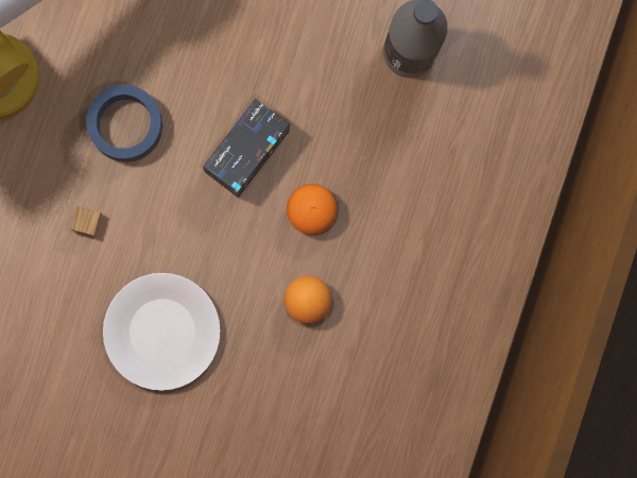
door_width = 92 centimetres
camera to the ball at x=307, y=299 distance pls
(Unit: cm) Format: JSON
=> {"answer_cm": 257}
